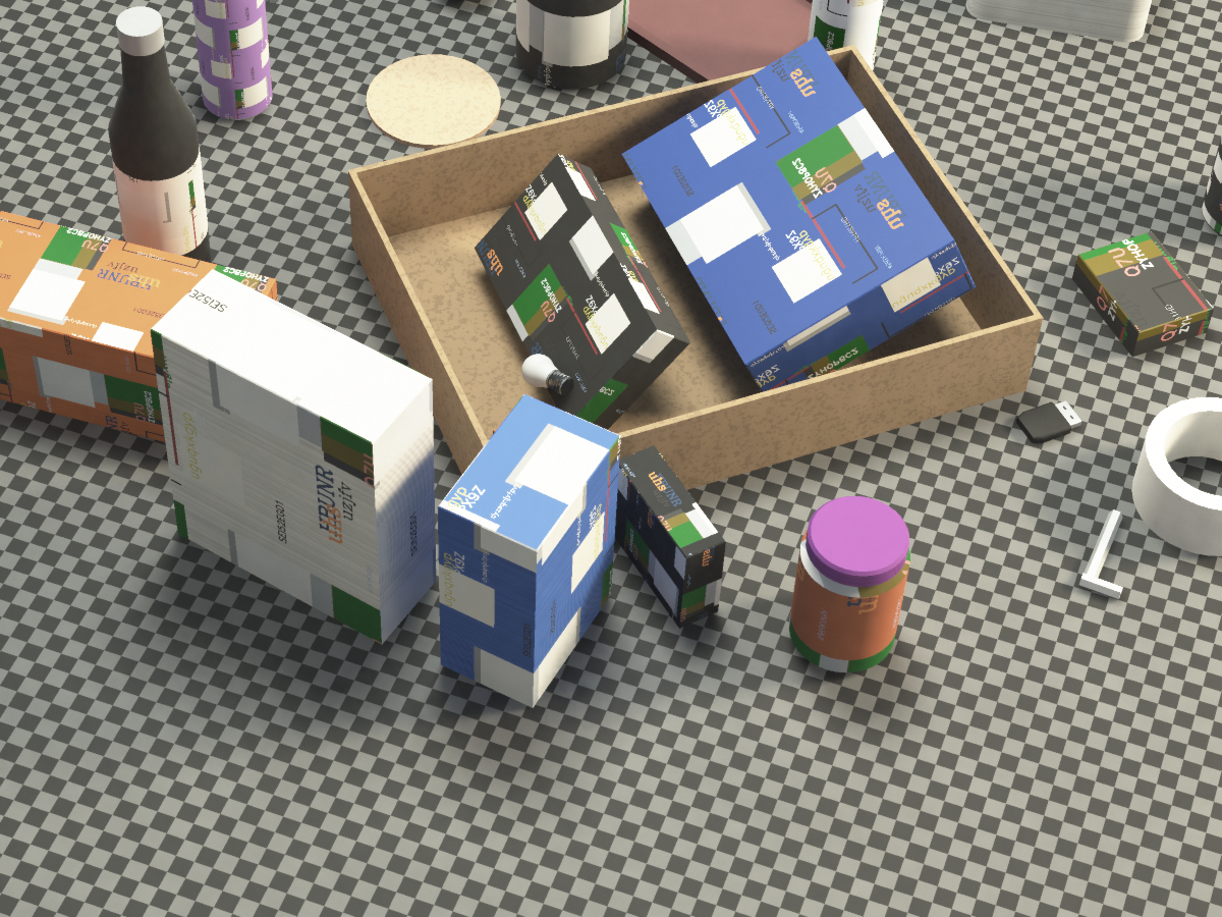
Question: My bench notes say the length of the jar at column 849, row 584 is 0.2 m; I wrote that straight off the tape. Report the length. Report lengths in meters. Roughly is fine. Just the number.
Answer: 0.2

